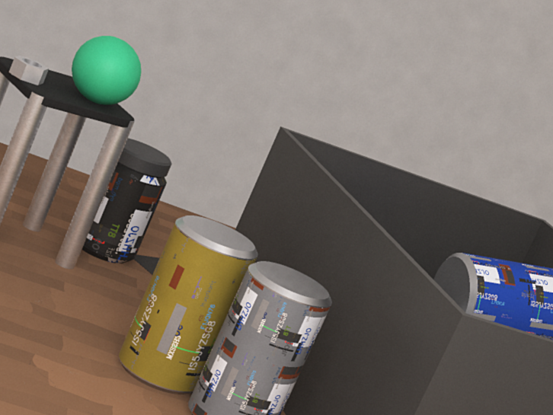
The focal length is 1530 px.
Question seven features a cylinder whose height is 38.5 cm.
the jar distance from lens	134.4 cm.
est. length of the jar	10.9 cm.
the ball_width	5.6 cm.
